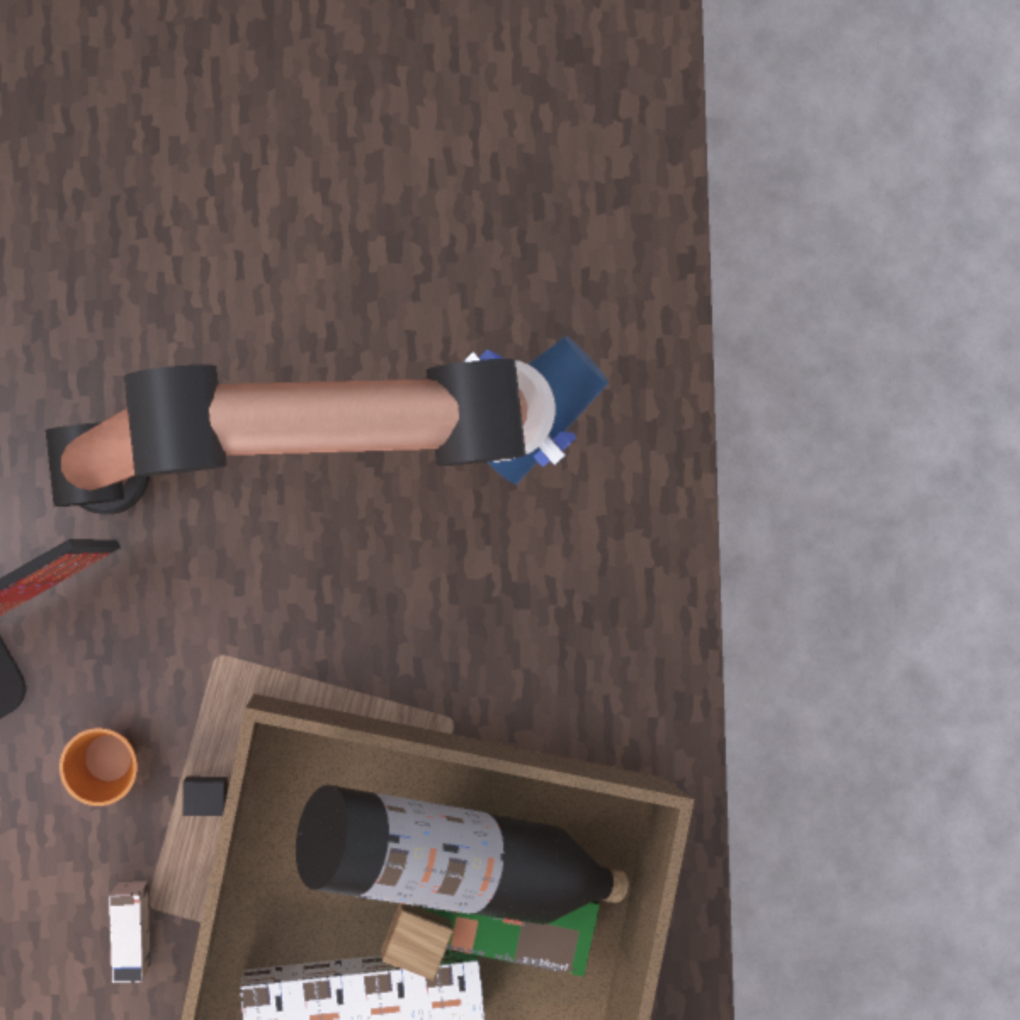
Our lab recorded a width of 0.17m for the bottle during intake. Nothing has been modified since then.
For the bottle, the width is 0.17m.
